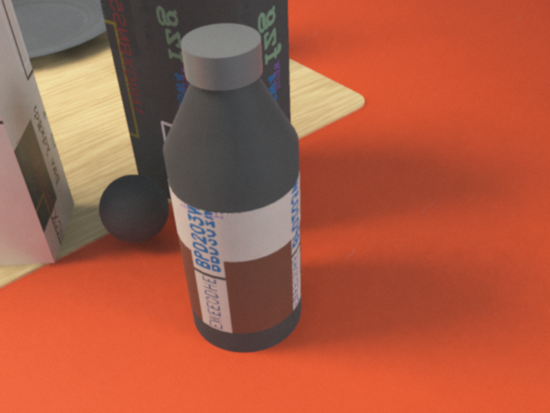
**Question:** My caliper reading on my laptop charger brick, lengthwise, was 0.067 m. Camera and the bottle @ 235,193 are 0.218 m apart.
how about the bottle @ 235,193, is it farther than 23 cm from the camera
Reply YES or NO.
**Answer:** NO

